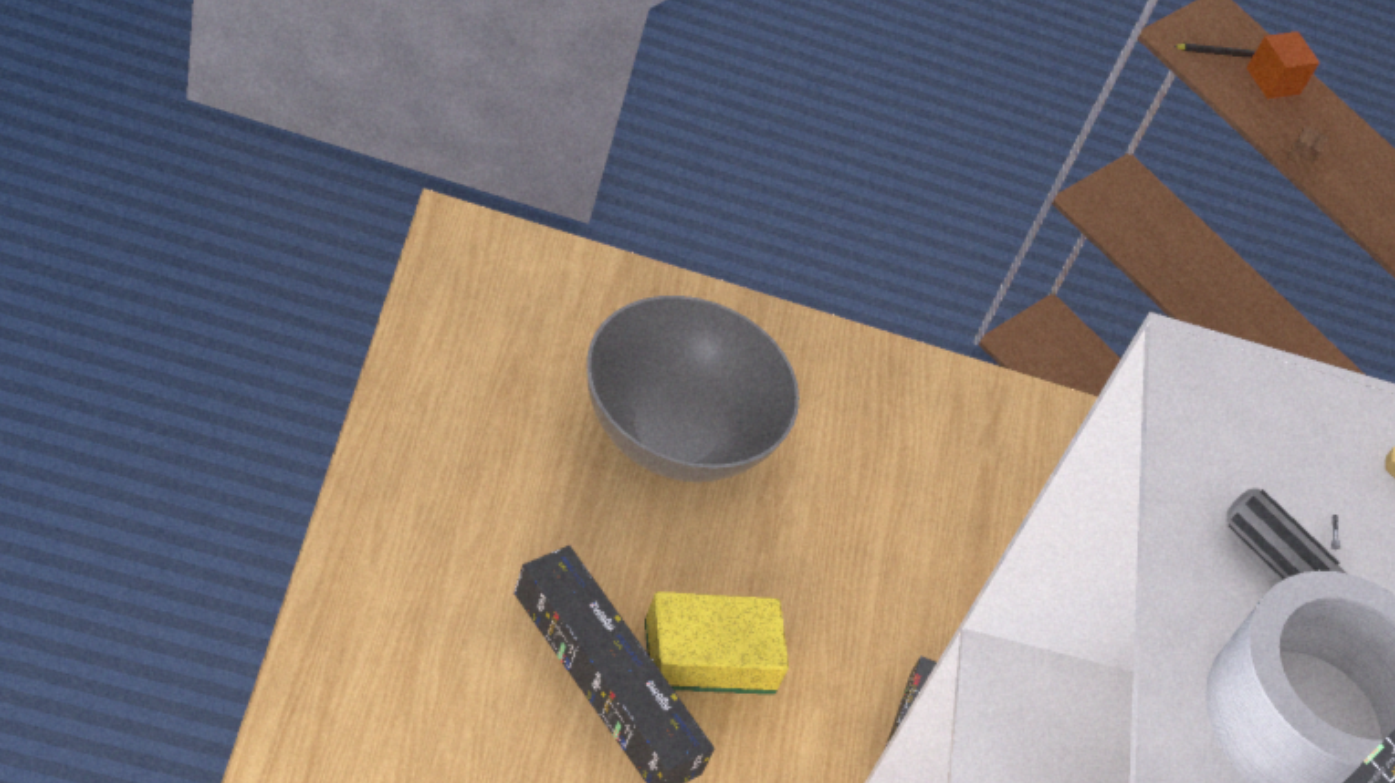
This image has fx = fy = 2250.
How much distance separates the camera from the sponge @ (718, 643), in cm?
Somewhere near 167 centimetres.
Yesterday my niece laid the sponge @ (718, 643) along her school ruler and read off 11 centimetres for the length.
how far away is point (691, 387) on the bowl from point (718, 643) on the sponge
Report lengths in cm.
I get 28 centimetres.
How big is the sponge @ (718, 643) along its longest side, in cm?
11 centimetres.
